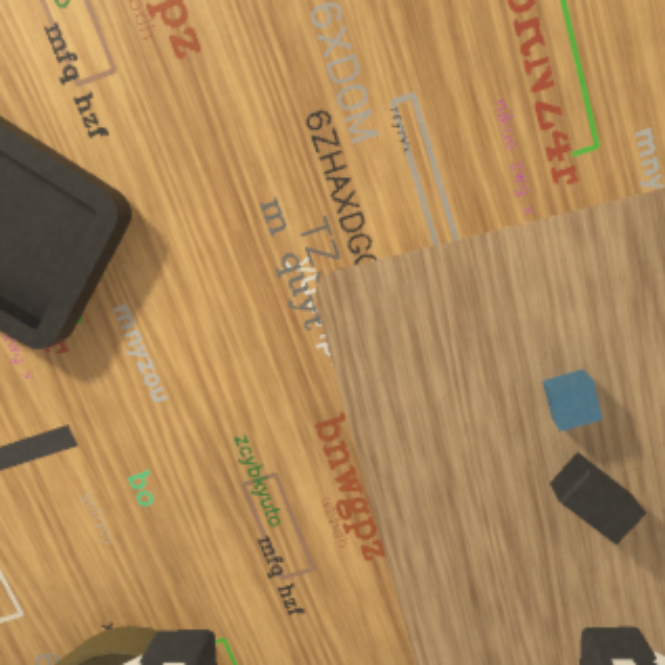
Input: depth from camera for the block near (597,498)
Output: 28.4cm
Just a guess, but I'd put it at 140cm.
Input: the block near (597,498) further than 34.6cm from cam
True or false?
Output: false
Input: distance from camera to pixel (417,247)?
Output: 30cm
